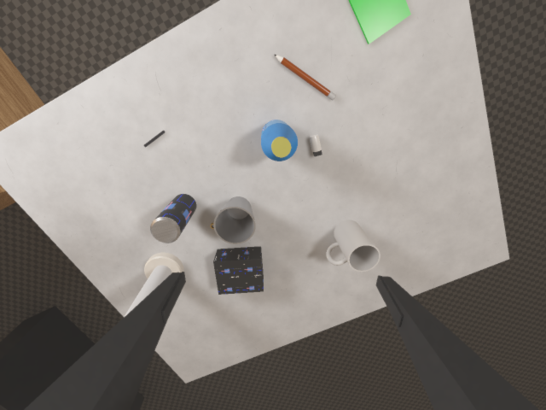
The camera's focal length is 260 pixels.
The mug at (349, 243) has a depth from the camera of 0.54 m.
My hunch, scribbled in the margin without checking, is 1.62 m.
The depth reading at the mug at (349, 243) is 0.54 m.
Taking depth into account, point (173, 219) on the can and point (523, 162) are 1.77 m apart.
